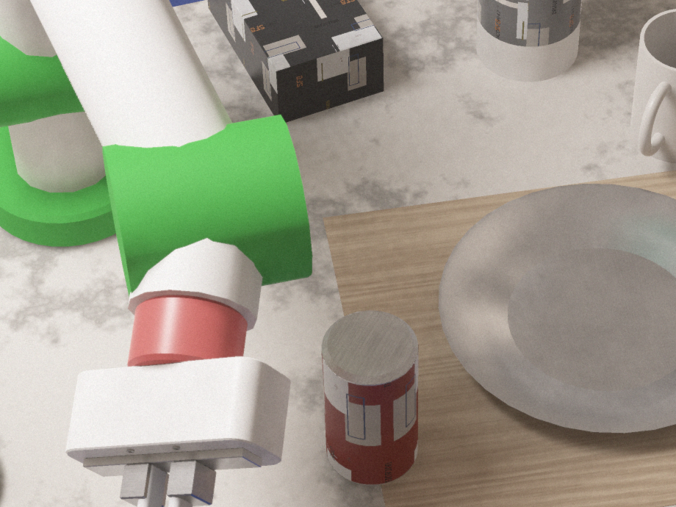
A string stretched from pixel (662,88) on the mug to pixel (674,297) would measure 0.17 m.
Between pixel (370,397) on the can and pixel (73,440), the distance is 0.22 m.
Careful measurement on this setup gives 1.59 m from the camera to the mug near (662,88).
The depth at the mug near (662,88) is 1.59 m.
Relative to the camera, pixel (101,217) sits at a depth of 1.59 m.
